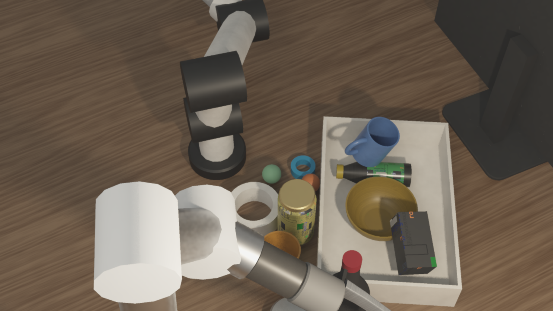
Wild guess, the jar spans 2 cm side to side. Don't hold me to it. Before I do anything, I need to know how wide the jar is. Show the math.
Depth ≈ 139.2 cm
Opposite edges: (277, 210), (315, 213)
Size in pixels = √((315 − 277)² + (213 − 210)²) = 38 px
Focal length ≈ 750 px
Real size = depth × size in pixels ÷ focal length = 139.2 × 38 ÷ 750 = 7.1 cm
